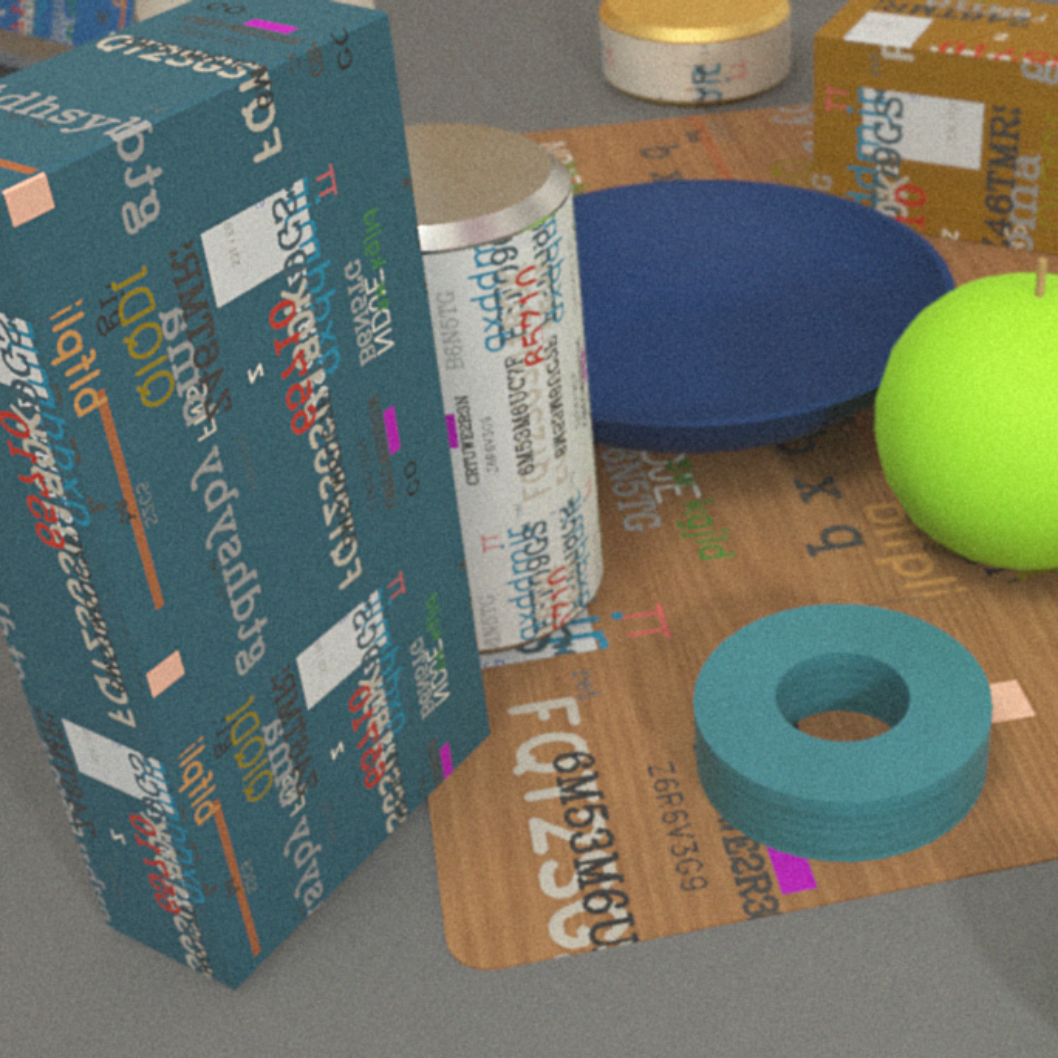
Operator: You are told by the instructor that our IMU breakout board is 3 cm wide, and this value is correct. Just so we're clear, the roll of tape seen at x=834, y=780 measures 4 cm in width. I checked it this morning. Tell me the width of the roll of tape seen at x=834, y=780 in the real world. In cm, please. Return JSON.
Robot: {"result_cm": 4}
